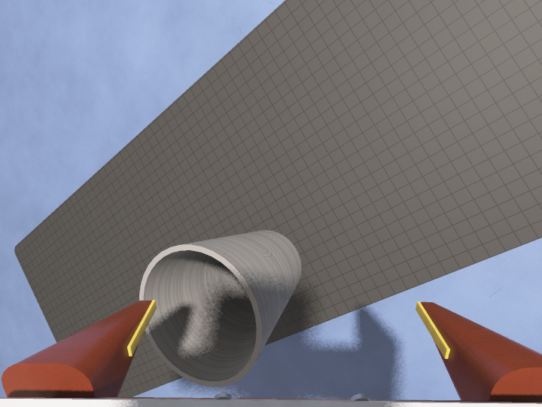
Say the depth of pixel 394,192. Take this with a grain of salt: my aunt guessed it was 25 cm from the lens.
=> 21 cm
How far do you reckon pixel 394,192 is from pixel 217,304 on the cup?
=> 14 cm
